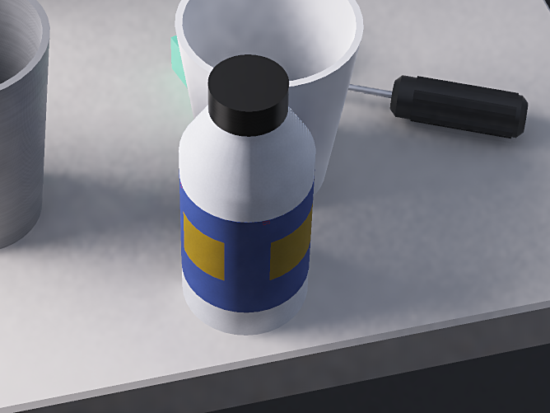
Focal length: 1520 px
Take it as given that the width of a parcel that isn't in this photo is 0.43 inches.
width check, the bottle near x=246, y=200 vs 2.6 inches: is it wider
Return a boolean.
false
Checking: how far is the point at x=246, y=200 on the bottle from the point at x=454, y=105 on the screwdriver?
approx. 6.4 inches
